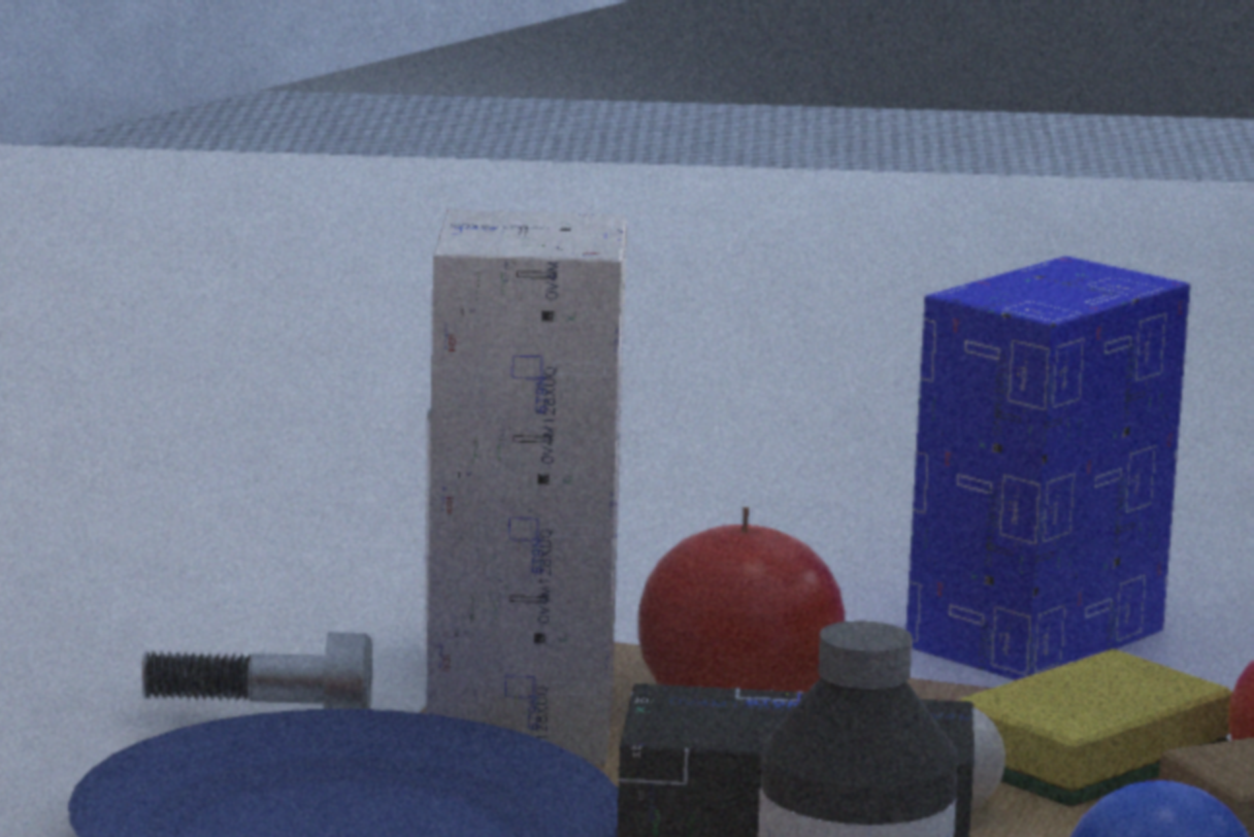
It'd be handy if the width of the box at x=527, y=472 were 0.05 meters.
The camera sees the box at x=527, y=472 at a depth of 1.59 meters.
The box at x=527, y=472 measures 0.07 meters across.
